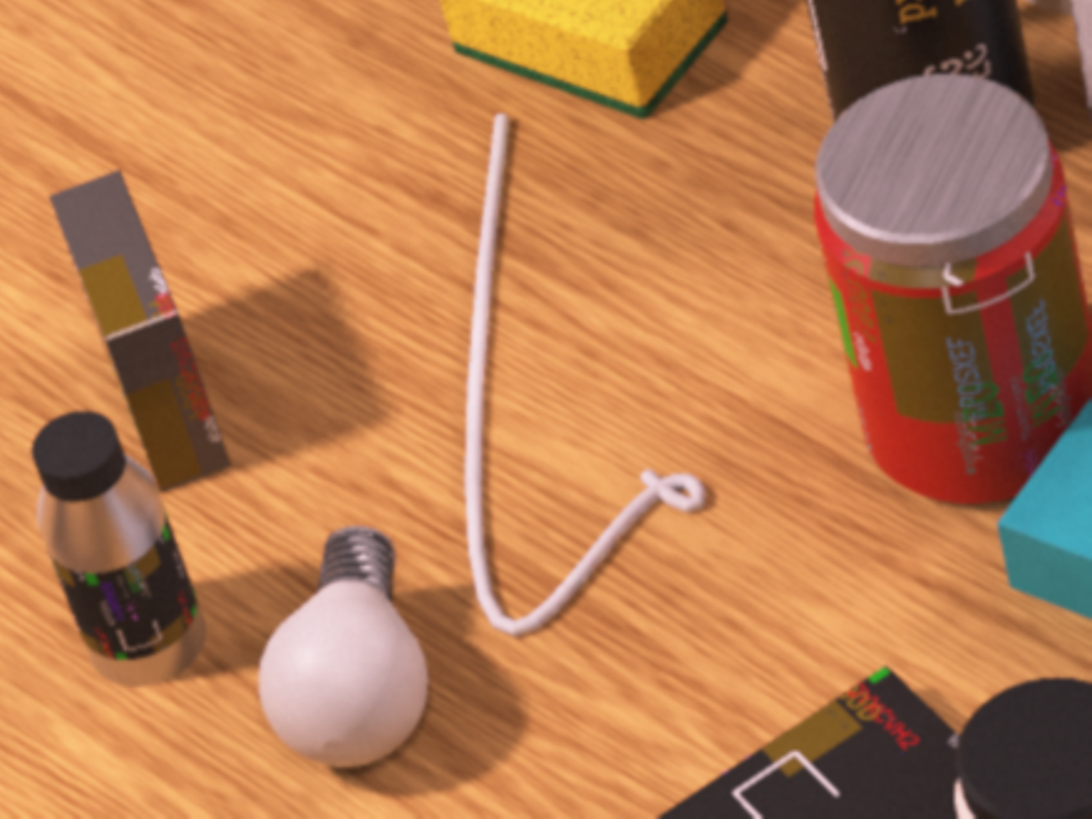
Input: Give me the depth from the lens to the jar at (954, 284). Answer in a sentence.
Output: The jar at (954, 284) sits about 6.2ft away.
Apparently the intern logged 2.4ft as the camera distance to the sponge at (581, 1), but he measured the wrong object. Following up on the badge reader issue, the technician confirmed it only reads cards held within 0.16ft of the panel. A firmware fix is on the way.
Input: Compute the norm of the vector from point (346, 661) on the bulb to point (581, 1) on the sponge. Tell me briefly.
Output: Around 1.1ft, point to point.
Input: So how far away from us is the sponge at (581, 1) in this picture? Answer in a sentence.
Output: It's about 7ft away.
